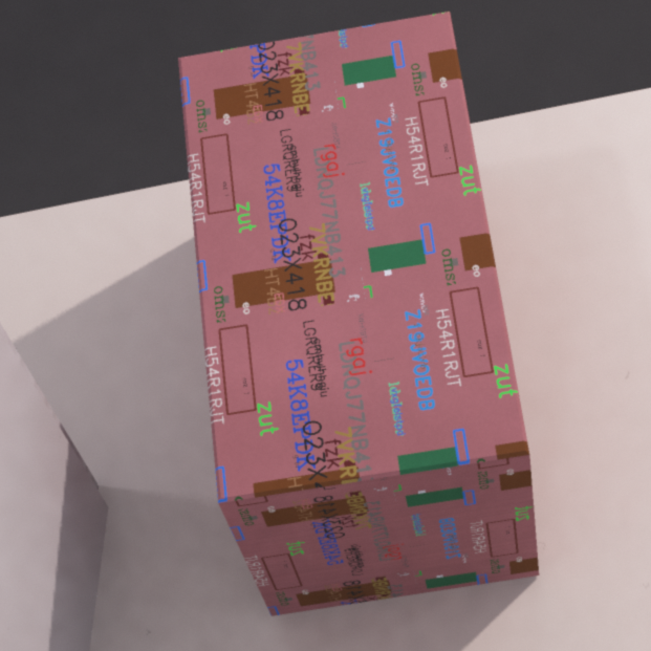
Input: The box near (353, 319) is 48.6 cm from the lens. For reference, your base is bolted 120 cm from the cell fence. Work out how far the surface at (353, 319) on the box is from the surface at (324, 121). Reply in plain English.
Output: Straight line: 6.5 cm.
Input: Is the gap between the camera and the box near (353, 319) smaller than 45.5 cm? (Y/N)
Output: N
